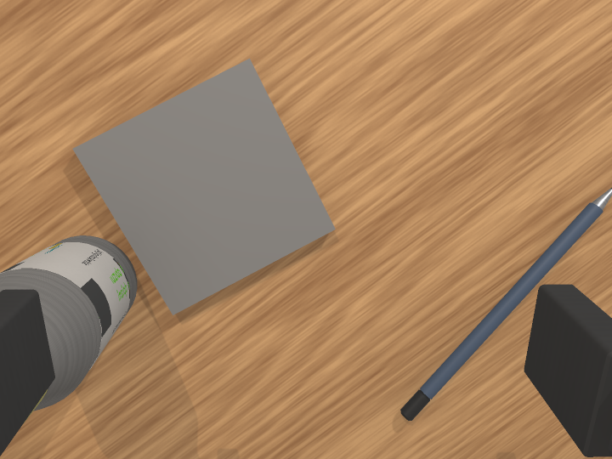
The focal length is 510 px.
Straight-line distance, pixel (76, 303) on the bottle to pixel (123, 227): 6.2 centimeters.
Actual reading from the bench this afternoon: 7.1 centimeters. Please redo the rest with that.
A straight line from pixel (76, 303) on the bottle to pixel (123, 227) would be 7.1 centimeters long.
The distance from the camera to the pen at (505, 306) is 27.1 centimeters.
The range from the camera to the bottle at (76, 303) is 17.2 centimeters.
